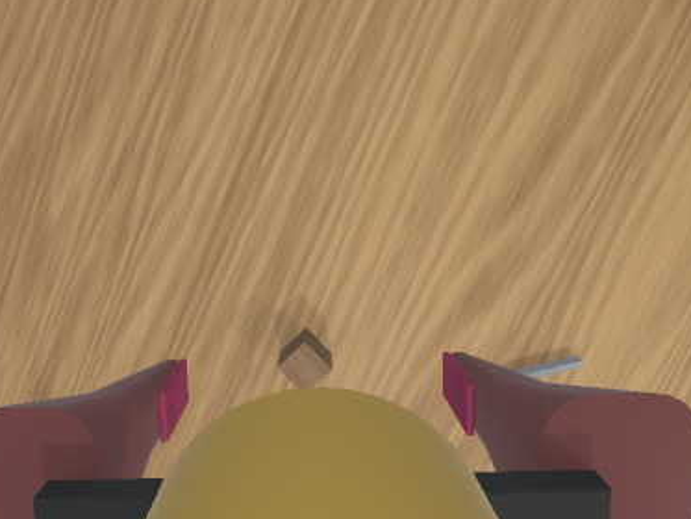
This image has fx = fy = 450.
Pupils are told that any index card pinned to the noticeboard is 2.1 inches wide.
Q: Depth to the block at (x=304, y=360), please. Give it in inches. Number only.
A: 12.4
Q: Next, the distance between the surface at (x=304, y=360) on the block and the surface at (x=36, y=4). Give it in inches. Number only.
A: 12.3
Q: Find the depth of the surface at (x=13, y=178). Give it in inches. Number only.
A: 11.8
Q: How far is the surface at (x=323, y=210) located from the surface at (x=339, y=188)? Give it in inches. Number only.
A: 0.8
